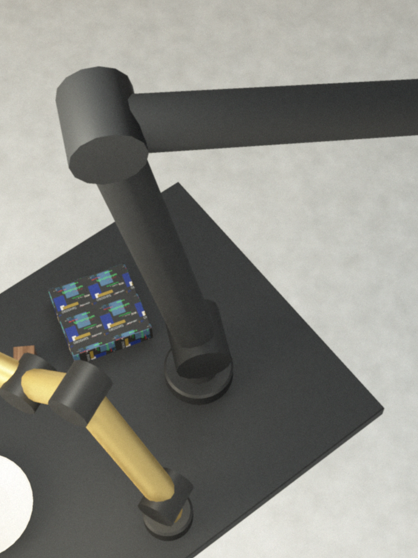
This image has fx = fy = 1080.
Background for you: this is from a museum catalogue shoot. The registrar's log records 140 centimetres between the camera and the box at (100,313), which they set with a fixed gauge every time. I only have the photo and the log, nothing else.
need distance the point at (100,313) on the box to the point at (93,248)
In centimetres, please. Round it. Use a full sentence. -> In the real scene, the point at (100,313) on the box and the point at (93,248) are separated by 12 centimetres, point to point.
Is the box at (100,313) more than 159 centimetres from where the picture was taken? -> no
